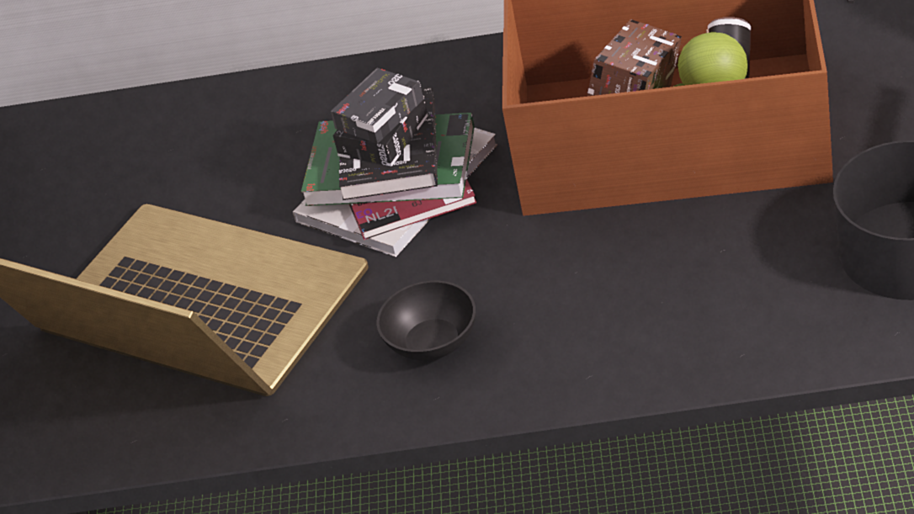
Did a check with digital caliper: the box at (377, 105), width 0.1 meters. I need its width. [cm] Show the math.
Real size = 10.0 cm, as given
There's nothing to calculate: the width is 10.0 cm.
